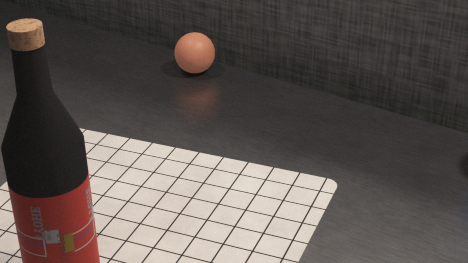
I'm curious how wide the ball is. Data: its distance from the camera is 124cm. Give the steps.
Distance from the camera ≈ 124.0 cm (as stated)
Opposite edges: (180, 67), (208, 38)
Size in pixels = √((208 − 180)² + (67 − 38)²) = 40 px
Focal length ≈ 800 px
True size = distance from the camera × size in pixels / focal length = 124.0 × 40 / 800 = 6.2 cm
